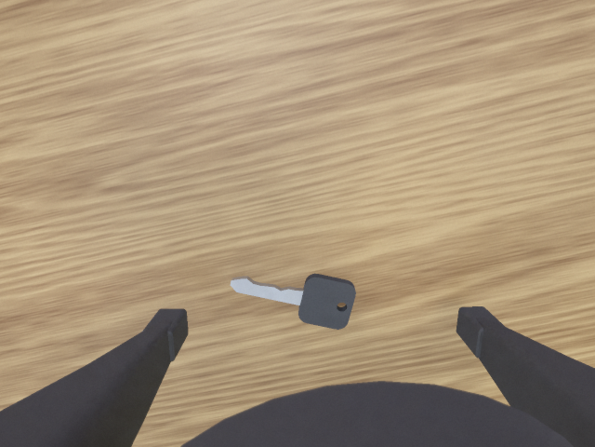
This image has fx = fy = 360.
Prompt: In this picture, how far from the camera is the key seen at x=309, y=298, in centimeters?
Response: 14

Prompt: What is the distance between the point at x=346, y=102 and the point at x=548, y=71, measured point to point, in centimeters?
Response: 6.8

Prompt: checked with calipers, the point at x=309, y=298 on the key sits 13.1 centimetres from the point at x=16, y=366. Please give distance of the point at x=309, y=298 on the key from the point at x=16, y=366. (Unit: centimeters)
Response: 13.1

